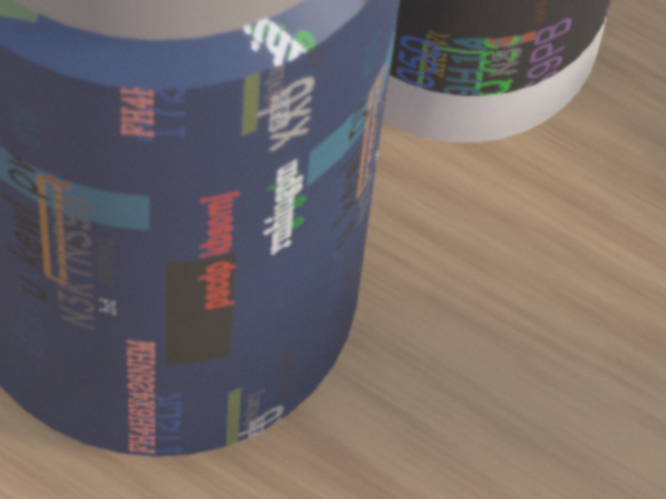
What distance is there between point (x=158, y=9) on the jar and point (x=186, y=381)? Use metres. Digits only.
0.096

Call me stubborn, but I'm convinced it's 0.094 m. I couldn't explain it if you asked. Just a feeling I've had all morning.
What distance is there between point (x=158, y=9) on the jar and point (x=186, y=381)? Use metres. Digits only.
0.096

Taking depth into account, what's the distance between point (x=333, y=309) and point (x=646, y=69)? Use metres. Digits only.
0.088

